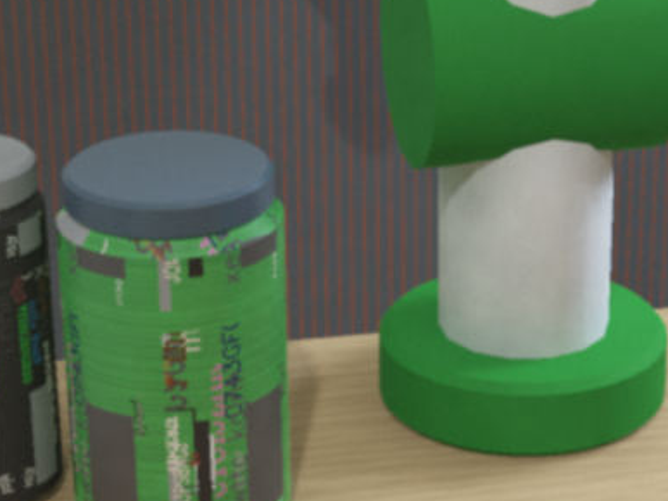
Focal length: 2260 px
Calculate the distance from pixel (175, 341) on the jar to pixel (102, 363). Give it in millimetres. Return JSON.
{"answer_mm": 32}
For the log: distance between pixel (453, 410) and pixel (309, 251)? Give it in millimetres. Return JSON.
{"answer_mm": 469}
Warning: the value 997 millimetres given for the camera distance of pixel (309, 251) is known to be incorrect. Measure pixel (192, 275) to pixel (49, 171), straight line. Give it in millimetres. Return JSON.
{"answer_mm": 547}
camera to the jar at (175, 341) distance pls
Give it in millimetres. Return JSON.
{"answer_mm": 837}
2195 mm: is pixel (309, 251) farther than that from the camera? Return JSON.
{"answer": false}
